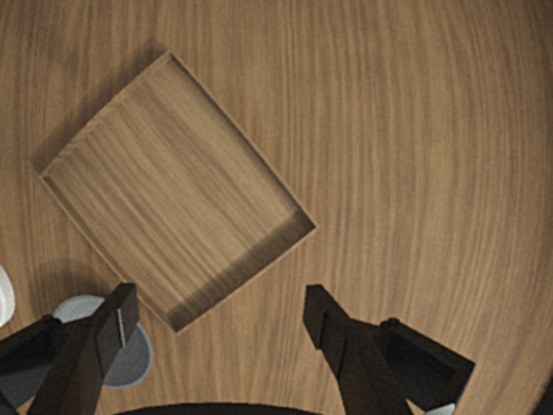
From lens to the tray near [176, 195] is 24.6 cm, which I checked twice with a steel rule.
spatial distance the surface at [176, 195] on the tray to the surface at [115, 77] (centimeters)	11.8
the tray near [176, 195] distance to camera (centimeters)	24.6
